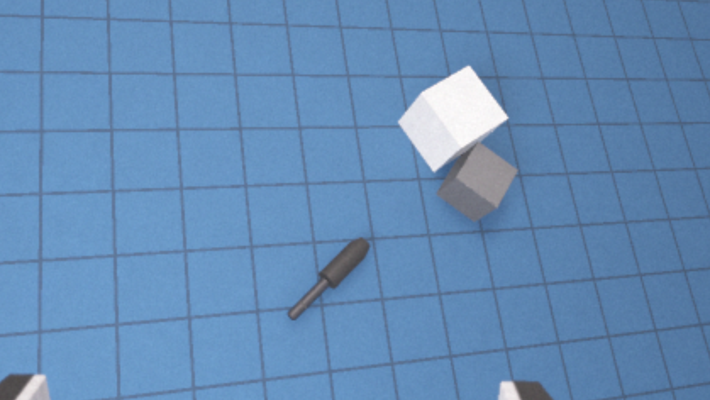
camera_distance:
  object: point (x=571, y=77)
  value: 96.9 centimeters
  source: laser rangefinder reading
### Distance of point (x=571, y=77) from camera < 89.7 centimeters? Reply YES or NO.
NO

